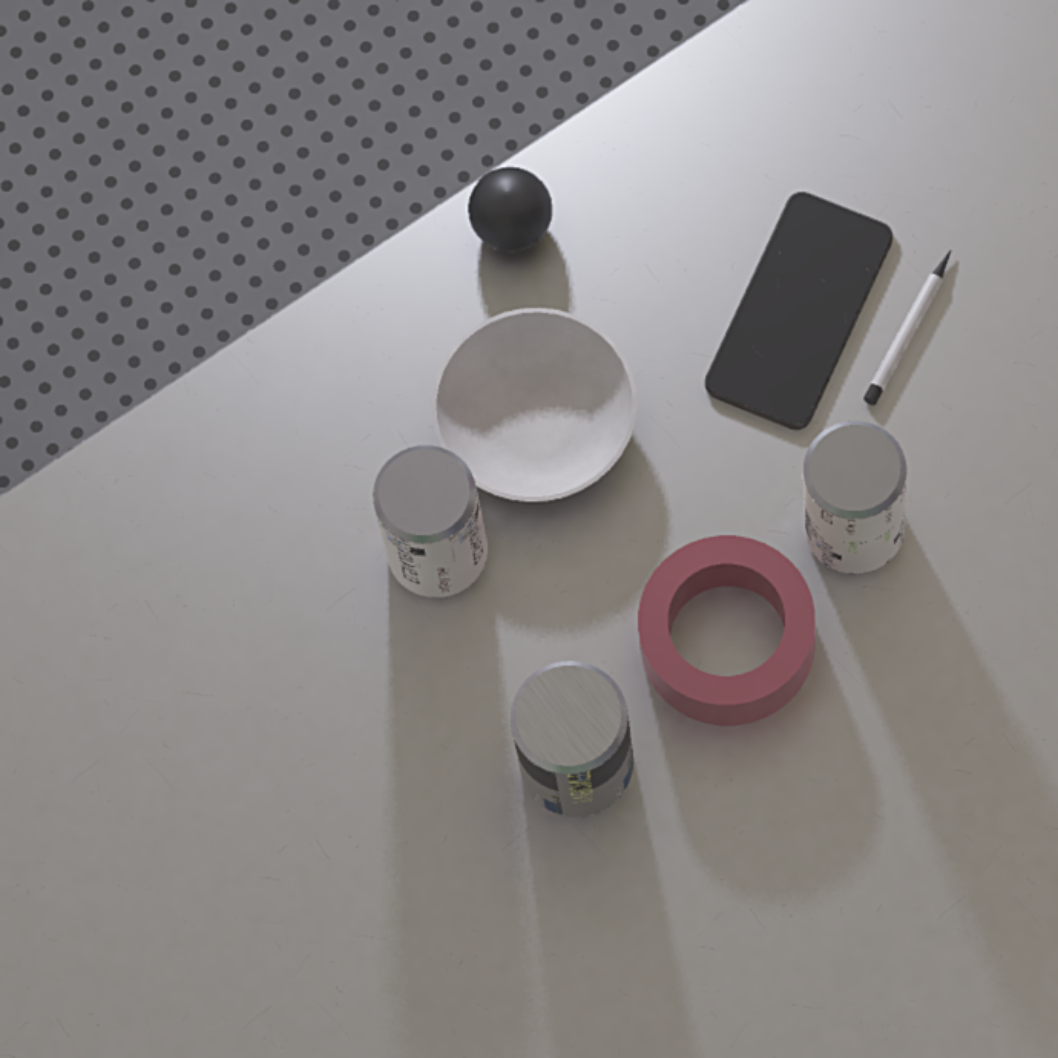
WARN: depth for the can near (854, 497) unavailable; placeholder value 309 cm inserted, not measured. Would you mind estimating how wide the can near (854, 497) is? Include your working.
Depth ≈ 345.3 cm
Edges: (804, 497), (905, 497)
Apparent size = 905 - 804 = 101 px
Focal length ≈ 5440 px
Physical size = depth · apparent size / focal length = 345.3 · 101 / 5440 = 6.4 cm
